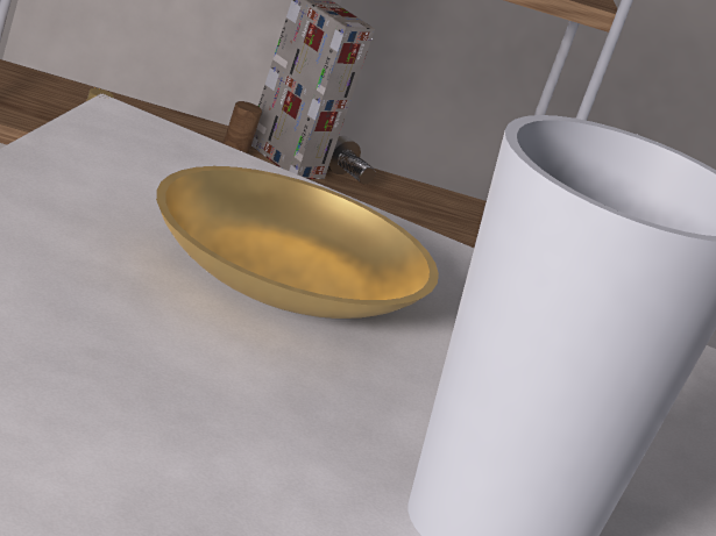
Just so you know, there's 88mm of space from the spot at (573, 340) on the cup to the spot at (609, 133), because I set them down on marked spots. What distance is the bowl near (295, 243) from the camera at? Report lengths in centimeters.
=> About 85.2 centimetres.
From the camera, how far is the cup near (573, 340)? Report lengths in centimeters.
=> About 62.3 centimetres.
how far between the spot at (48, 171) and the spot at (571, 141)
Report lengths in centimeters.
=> About 26.4 centimetres.
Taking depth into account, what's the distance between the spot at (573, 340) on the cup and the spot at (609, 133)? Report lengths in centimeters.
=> 8.8 centimetres.
